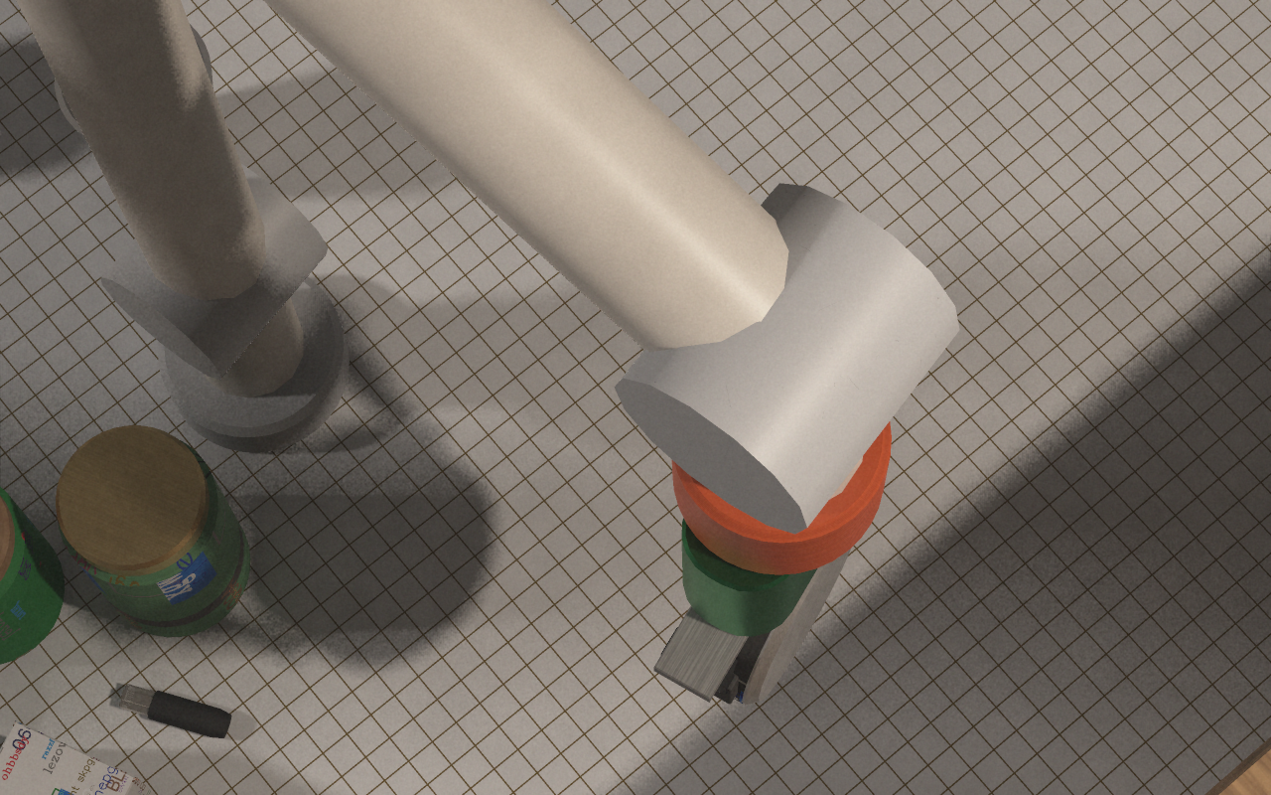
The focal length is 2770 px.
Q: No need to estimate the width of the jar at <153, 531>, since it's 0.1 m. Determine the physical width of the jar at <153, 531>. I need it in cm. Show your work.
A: Physical span ≈ 10.0 cm (given)
So the width is 10.0 cm.
